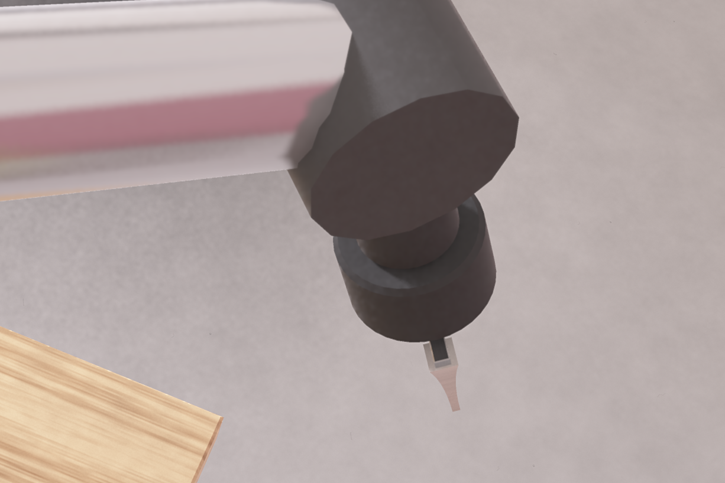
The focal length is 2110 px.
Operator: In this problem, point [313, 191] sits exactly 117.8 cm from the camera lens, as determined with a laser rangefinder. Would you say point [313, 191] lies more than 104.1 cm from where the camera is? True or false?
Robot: True
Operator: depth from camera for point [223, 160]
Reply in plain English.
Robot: That's 114 cm.
